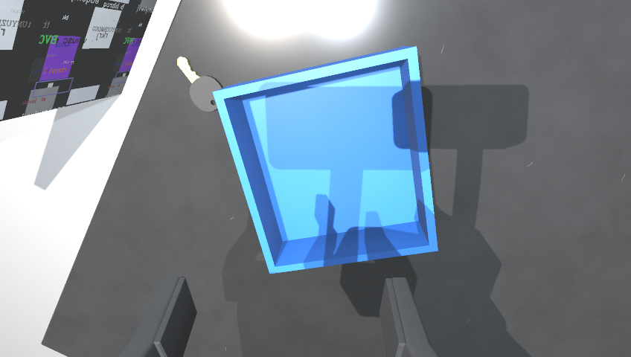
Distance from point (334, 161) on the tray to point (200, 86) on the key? 118 millimeters
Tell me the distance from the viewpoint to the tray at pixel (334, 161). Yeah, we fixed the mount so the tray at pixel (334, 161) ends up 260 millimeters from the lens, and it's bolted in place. 260 millimeters
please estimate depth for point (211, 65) 244 millimeters
